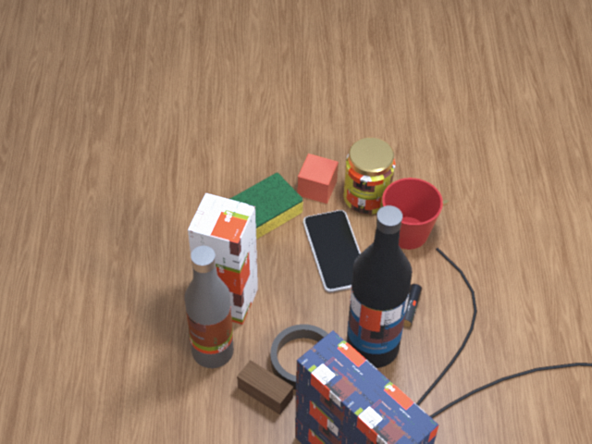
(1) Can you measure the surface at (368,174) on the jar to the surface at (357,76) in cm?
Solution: Approximately 32 centimetres
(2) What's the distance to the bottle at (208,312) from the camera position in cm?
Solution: Approximately 137 centimetres
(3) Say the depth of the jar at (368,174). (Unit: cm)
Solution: Approximately 157 centimetres
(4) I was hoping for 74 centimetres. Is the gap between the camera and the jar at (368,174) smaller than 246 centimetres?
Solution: Yes
